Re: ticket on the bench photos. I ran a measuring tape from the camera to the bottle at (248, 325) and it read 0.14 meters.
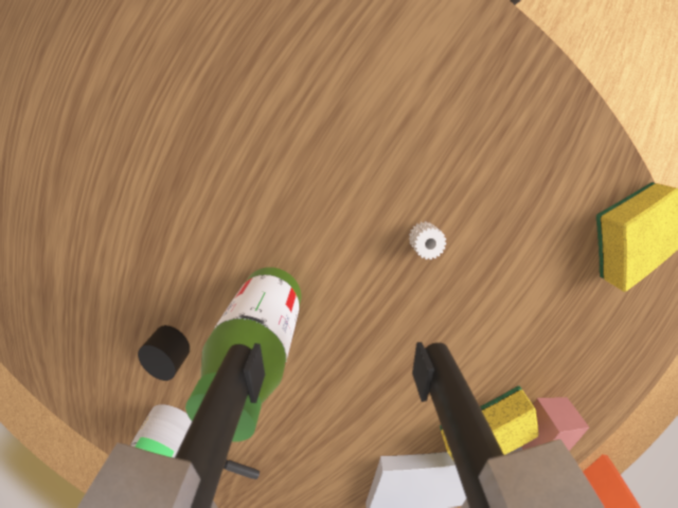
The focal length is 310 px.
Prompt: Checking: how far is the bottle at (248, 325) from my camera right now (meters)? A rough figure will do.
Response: The camera is separated from the bottle at (248, 325) by 0.14 meters.

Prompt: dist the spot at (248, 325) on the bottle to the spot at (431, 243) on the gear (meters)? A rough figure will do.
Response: The straight-line distance between the spot at (248, 325) on the bottle and the spot at (431, 243) on the gear is 0.13 meters.

